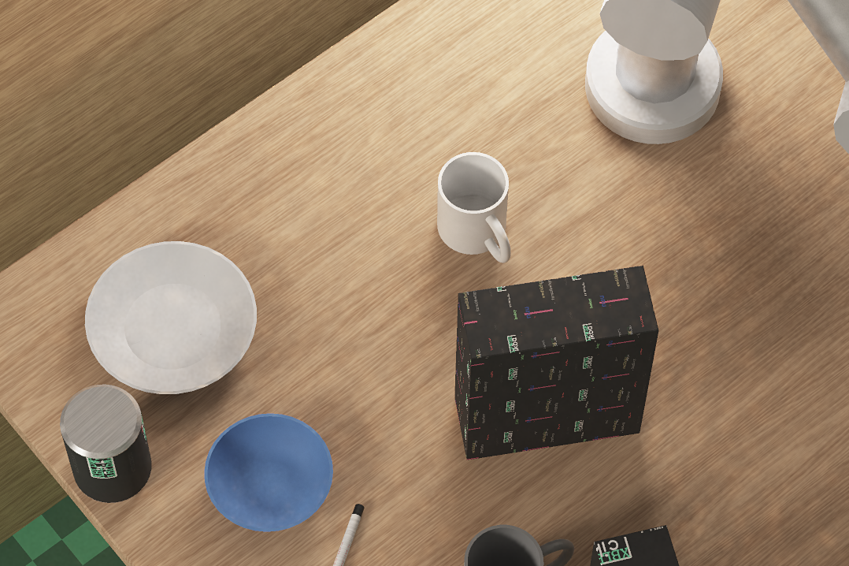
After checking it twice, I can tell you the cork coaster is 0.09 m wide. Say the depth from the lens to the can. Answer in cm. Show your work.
True size ≈ 7.2 cm
Edges: (68, 454), (145, 432)
Apparent size = sqrt((145 - 68)^2 + (454 - 432)^2) = 80 px
Focal length ≈ 2620 px
Depth = focal length * true size / apparent size = 2620 * 7.2 / 80 = 235.8 cm
